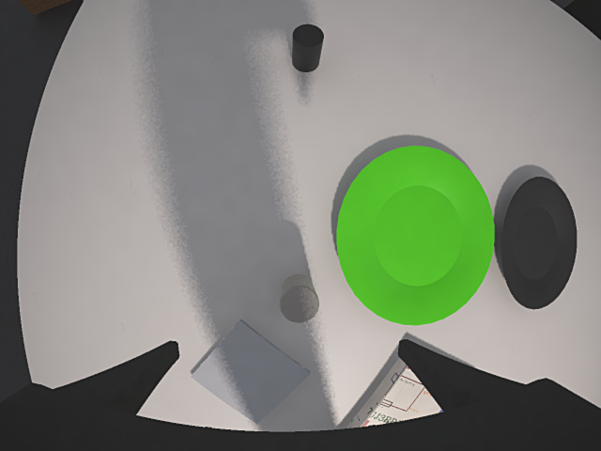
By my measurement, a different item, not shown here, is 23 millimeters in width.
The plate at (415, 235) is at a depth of 300 millimeters.
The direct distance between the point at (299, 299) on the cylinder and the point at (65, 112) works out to 407 millimeters.
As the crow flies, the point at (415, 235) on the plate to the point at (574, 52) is 593 millimeters.
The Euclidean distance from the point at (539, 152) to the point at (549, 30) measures 321 millimeters.
